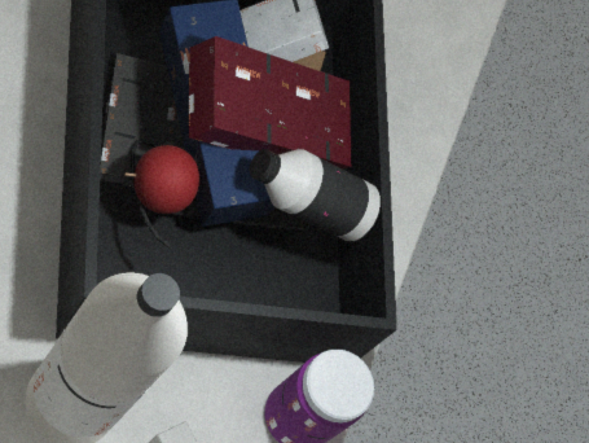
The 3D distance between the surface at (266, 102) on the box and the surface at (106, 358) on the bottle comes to 0.36 m.
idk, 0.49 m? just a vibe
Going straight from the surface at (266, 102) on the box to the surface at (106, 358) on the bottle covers 0.36 m.
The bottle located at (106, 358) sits 1.24 m from the camera.
